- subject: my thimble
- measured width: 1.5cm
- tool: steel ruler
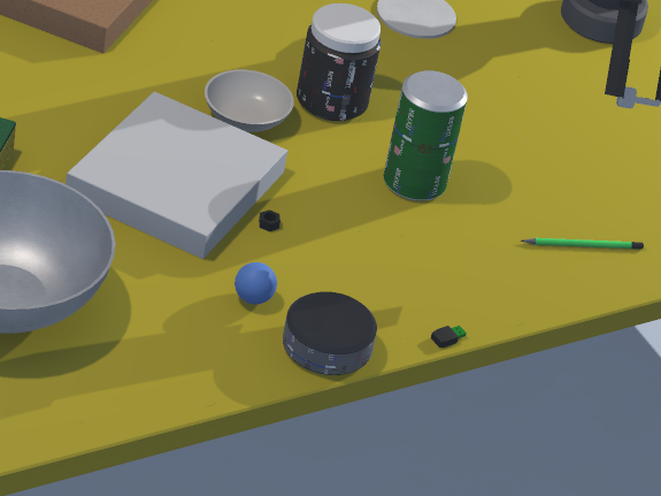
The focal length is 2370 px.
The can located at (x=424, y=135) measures 6cm across.
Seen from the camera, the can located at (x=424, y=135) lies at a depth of 236cm.
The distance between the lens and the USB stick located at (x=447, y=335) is 226cm.
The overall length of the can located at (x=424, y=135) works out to 13cm.
